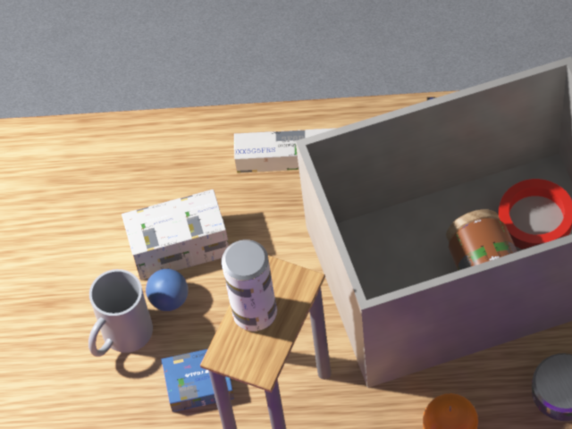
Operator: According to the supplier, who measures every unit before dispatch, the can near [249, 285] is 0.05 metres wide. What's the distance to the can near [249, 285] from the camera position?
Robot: Depth: 2.1 metres.
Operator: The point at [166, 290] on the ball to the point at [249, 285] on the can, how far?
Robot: It comes to 0.37 metres.
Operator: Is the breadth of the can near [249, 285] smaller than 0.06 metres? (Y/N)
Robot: Y
